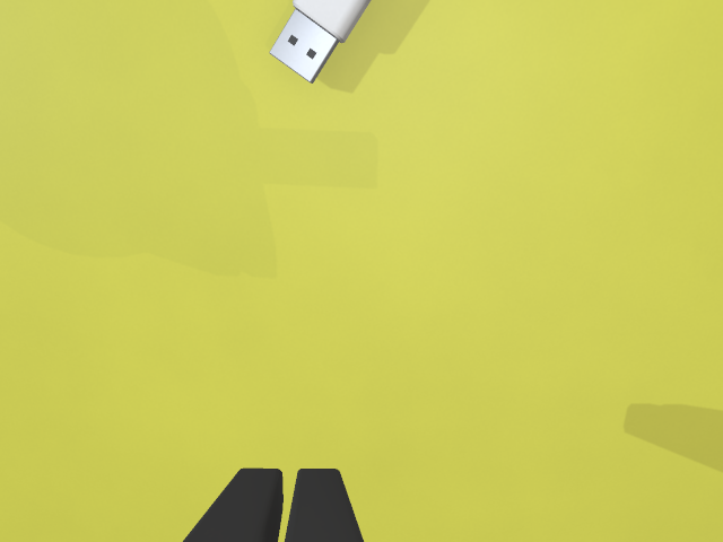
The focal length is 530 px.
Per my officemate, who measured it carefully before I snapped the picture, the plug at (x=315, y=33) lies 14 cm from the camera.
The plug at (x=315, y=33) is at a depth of 14 cm.
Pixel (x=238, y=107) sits 15.4 cm from the camera.
